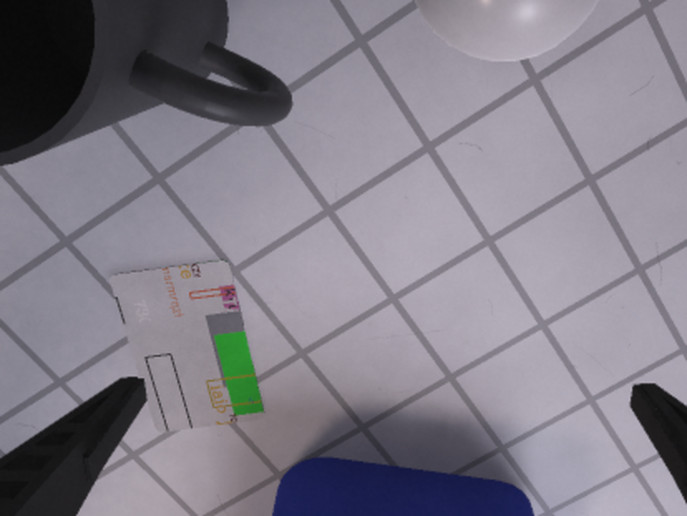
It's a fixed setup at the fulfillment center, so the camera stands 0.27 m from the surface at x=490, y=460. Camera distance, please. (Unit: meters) 0.27
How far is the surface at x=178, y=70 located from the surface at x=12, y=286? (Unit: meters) 0.159
